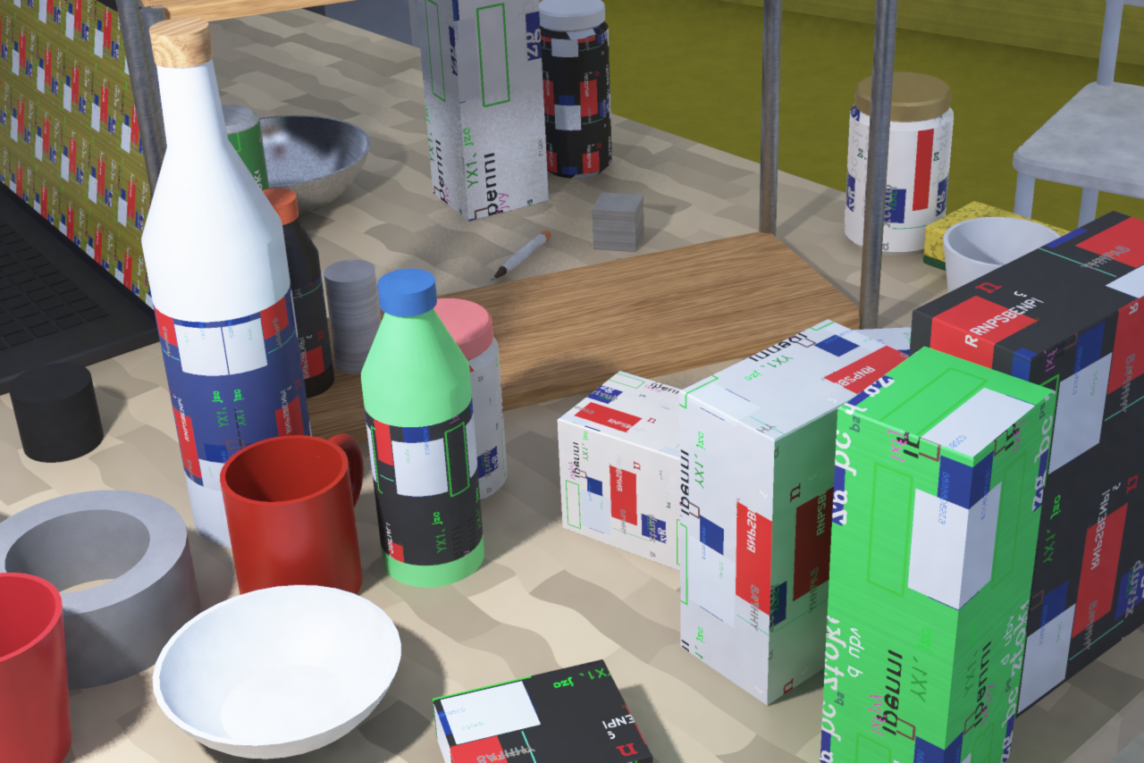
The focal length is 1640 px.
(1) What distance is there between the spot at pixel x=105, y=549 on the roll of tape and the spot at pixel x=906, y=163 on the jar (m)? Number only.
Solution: 0.64
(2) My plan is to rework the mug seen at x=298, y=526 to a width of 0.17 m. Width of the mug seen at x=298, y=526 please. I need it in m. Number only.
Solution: 0.068
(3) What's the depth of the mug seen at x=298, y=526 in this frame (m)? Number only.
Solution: 0.865
